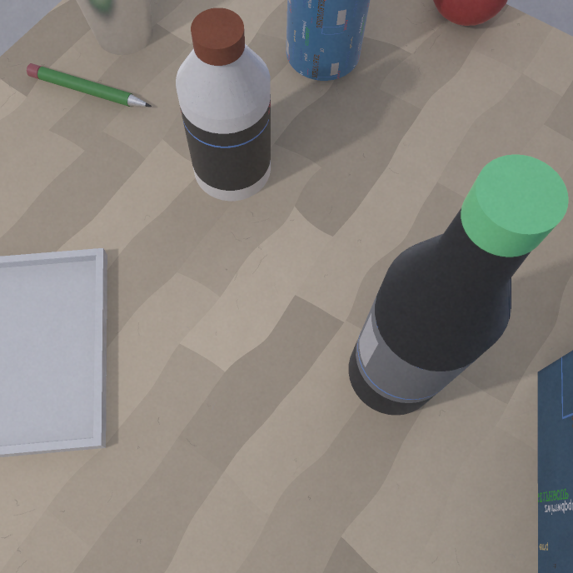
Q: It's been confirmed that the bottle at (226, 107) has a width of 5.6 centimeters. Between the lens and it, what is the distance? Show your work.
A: Real span = 5.6 cm (your figure)
Edges: (179, 104), (270, 104)
Span in pixels = 270 − 179 = 91 px
Focal length ≈ 620 px
Distance from the camera = focal length × real span / span in pixels = 620 × 5.6 / 91 = 38.2 cm
